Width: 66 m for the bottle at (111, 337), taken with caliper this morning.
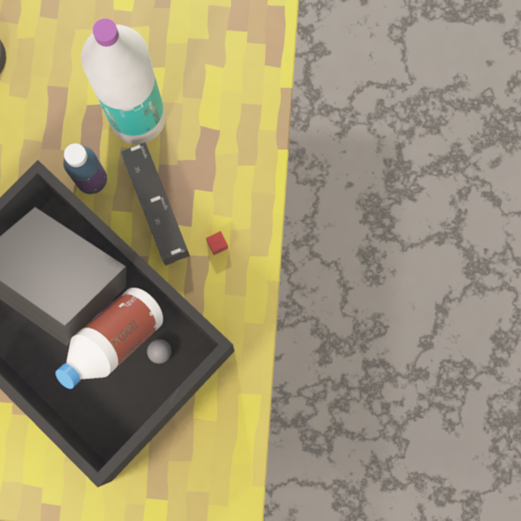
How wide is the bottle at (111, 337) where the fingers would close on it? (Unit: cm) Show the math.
66 m can't be right, so I'll go by the picture.
Distance from the camera ≈ 114.9 cm
Edges: (89, 322), (124, 359)
Apparent size = √((124 - 89)² + (359 - 322)²) = 51 px
Focal length ≈ 880 px
Actual size = distance from the camera × apparent size / focal length = 114.9 × 51 / 880 = 6.7 cm
